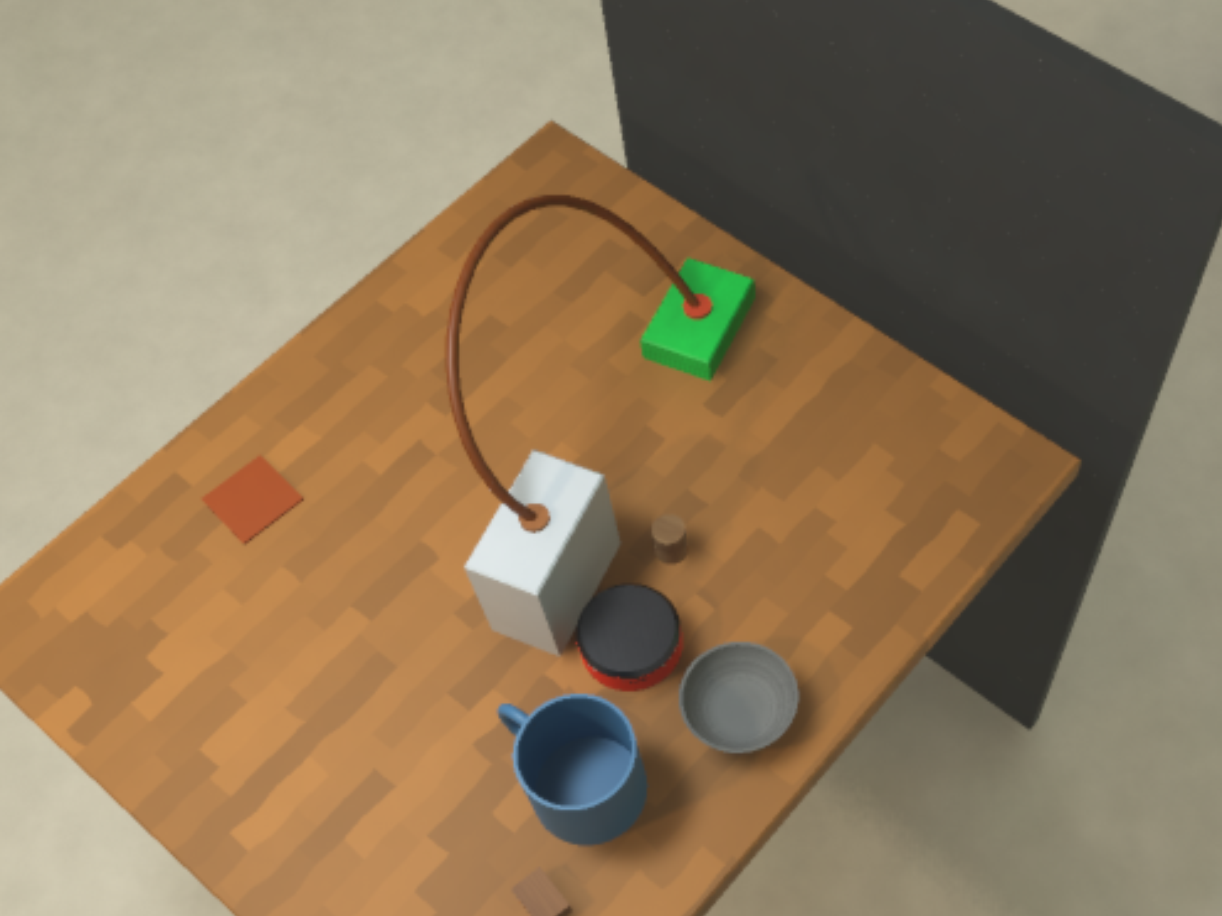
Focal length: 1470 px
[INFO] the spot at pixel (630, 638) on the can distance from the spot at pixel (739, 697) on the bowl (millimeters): 100
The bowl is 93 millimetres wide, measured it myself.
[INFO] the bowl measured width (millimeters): 93
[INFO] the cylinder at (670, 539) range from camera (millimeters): 1226
